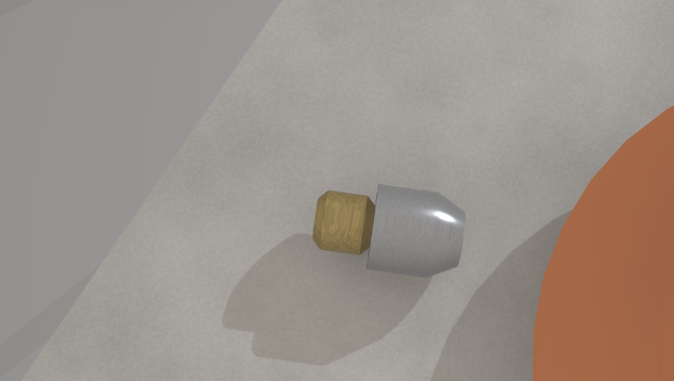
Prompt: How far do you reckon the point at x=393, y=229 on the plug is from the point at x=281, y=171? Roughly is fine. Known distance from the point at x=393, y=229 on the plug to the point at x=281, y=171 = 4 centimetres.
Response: 4 centimetres

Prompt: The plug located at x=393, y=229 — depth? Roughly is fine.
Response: 28 centimetres

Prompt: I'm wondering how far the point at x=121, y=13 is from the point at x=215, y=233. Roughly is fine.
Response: 35 centimetres

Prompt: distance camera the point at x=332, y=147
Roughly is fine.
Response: 31 centimetres

